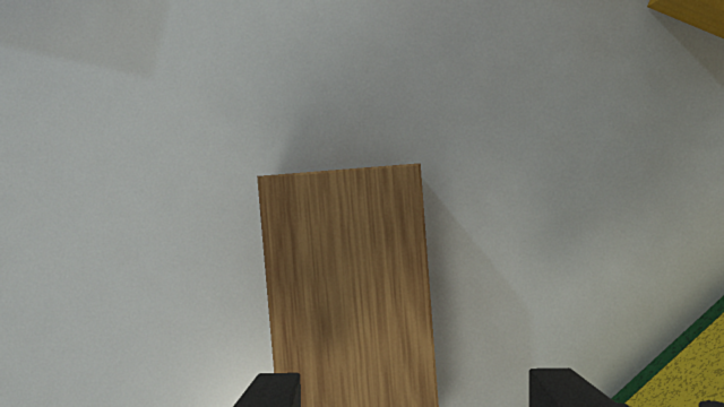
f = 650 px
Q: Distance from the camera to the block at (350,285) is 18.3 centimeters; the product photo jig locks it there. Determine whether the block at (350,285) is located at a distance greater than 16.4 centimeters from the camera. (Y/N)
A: Y
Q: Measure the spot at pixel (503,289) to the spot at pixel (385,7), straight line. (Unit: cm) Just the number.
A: 10.3
